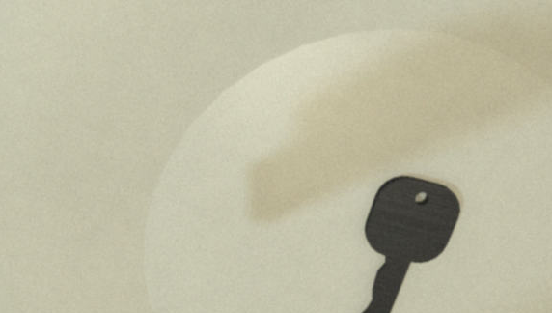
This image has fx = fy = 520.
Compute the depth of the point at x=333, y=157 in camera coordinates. 154 mm
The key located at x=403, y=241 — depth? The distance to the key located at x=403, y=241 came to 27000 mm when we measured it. Roughly 159 mm. The 27000 mm figure must have the wrong number or unit.
